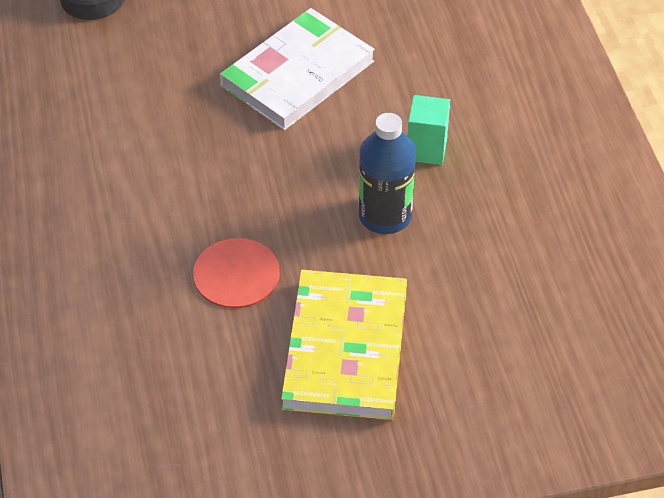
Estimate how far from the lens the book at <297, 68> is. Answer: About 2 meters from the camera.
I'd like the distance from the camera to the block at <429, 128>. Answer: About 1.88 meters from the camera.
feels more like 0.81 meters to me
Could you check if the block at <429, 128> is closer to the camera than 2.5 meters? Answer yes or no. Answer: Yes.
